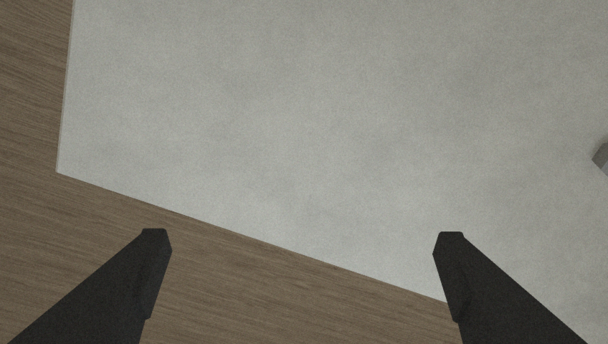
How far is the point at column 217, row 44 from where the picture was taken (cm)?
20
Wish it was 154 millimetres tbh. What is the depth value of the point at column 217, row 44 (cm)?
20
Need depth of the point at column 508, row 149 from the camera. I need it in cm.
23.1
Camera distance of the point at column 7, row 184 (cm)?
126.3
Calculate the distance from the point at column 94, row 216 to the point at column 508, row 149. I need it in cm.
138
